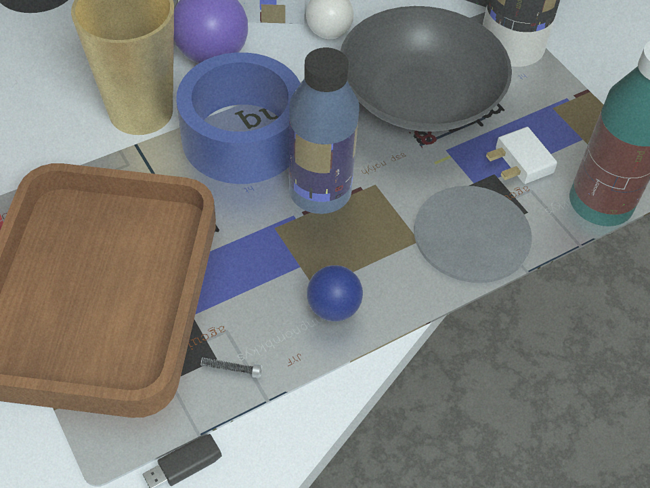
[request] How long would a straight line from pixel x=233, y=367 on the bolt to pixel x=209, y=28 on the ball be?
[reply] Close to 29.7 centimeters.
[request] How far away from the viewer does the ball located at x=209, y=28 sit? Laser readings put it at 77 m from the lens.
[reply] It looks closer to 77.1 centimeters, so I'd double-check that 77 m.
